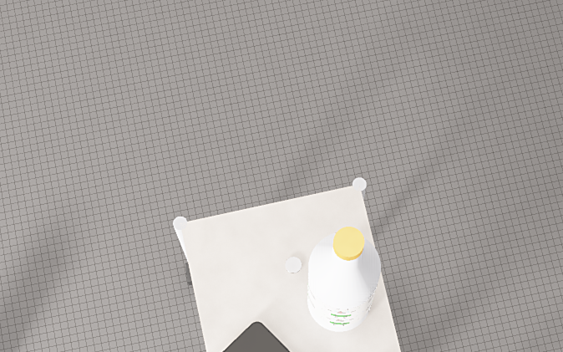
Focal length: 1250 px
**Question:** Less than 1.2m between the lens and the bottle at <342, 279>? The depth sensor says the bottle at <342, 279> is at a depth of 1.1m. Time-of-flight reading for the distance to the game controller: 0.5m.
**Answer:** yes

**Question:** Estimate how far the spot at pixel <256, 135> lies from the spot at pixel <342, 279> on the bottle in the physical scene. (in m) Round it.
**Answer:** 0.7m

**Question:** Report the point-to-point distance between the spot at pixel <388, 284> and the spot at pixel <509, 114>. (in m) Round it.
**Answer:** 0.3m

